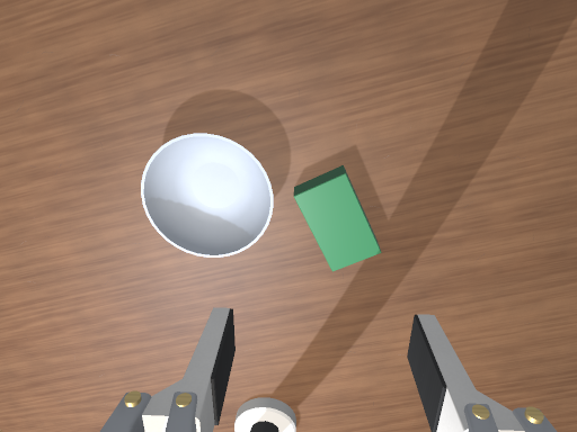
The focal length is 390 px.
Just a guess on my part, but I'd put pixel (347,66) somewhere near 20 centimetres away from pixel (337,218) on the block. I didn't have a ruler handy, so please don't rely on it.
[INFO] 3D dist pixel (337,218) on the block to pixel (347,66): 15.3 centimetres.
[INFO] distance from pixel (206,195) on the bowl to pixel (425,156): 24.2 centimetres.
